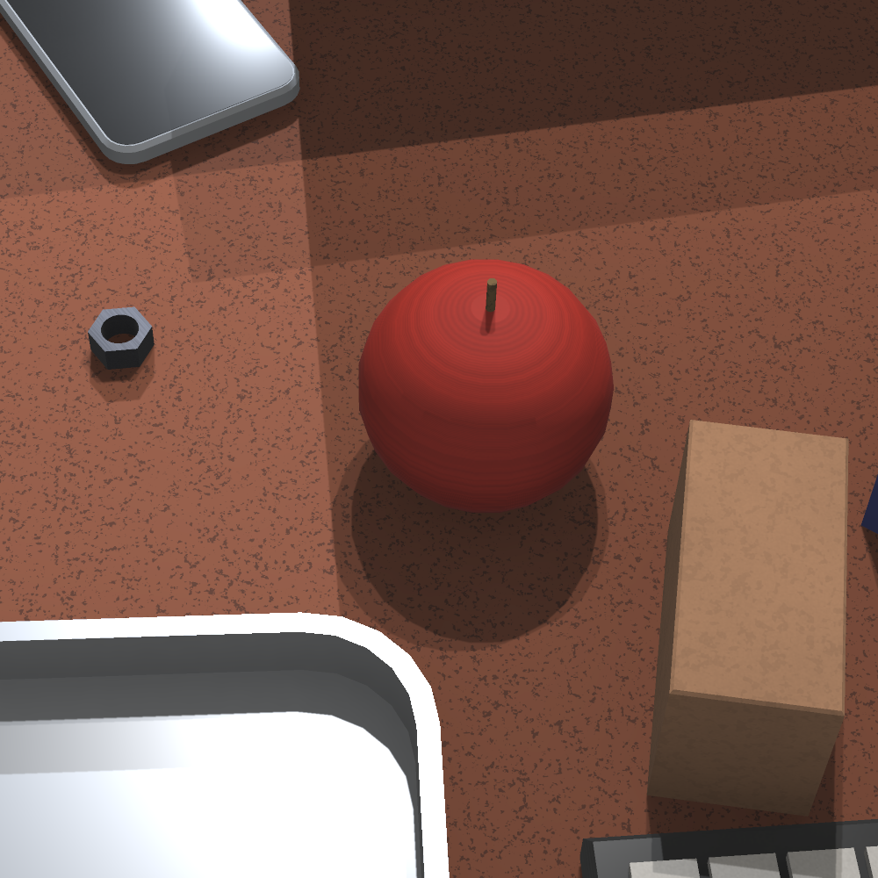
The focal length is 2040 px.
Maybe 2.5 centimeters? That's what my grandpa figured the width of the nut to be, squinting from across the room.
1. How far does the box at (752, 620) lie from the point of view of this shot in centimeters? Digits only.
48.4
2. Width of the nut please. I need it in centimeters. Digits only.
1.8
